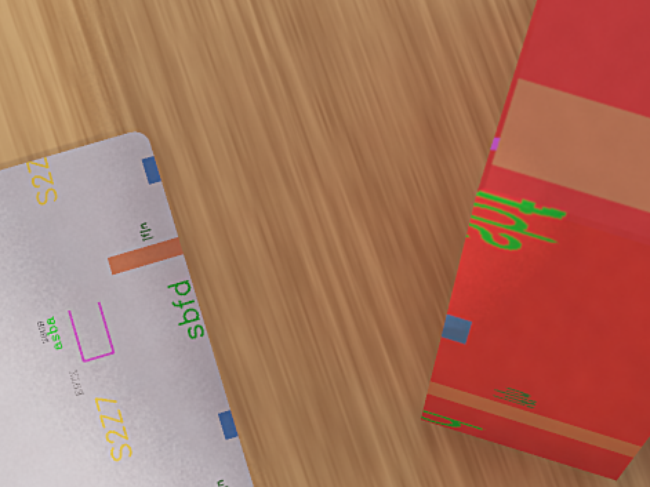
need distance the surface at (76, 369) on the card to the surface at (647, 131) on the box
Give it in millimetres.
That's roughly 205 mm.
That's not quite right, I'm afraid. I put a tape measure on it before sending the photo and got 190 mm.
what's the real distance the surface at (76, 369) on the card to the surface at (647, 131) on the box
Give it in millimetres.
190 mm, going by the figure you gave.
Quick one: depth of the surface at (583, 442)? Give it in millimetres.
It's 488 mm away.
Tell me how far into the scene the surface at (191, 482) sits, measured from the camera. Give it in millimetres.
513 mm.
